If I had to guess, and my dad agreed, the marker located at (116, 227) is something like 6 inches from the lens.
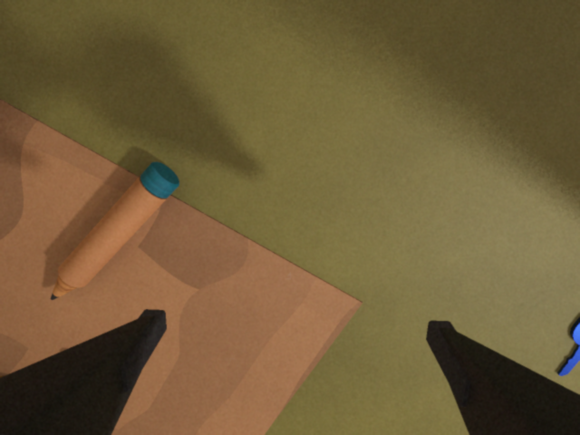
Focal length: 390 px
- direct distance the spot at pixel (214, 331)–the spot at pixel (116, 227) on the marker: 3 inches
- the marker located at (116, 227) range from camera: 8 inches
